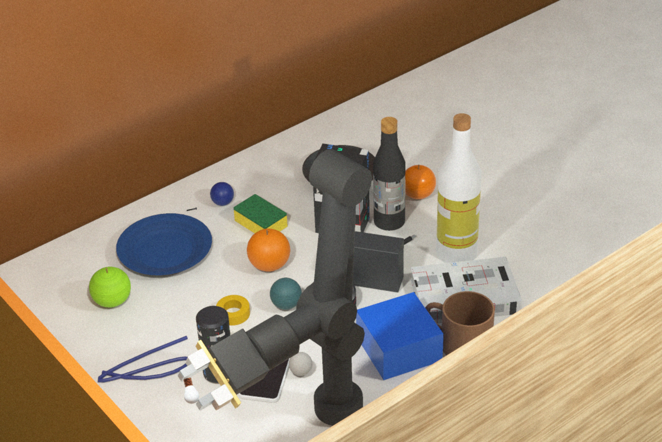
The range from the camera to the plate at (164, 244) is 2.44 m.
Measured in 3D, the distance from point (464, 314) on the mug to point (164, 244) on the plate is 0.6 m.
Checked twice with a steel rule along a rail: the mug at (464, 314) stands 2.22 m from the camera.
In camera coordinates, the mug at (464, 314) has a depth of 2.22 m.
